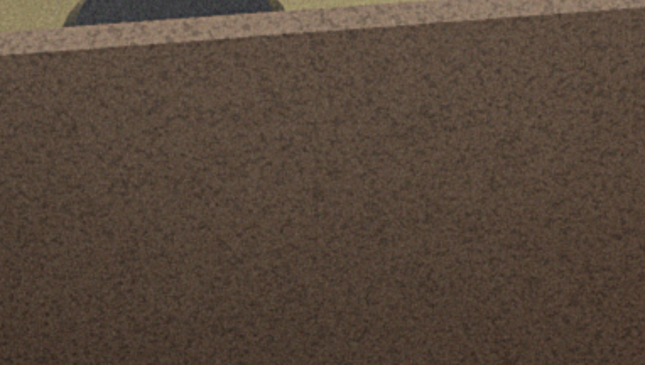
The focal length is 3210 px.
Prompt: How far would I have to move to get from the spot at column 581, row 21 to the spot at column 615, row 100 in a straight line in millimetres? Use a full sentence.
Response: In the real scene, the spot at column 581, row 21 and the spot at column 615, row 100 are separated by 22 millimetres, point to point.

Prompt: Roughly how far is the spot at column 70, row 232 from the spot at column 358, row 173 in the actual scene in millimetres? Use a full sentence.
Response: Measured in 3D, the distance from the spot at column 70, row 232 to the spot at column 358, row 173 is 57 millimetres.

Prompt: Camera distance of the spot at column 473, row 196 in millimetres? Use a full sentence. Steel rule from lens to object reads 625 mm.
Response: The spot at column 473, row 196 is at a depth of 625 millimetres.

